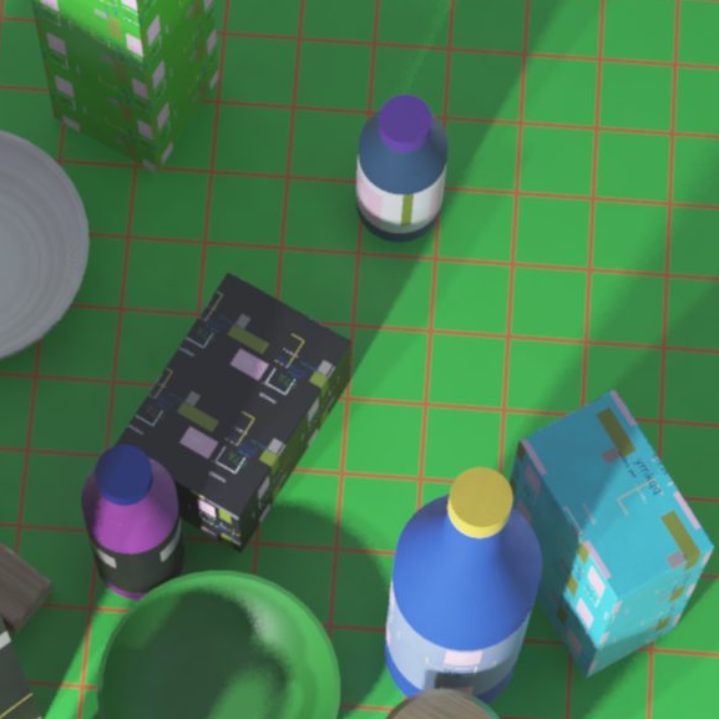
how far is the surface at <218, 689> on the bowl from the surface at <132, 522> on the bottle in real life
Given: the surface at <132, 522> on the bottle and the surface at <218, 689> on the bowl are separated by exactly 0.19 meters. 0.19 meters.
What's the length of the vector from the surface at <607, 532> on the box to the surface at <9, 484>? ~0.49 meters.
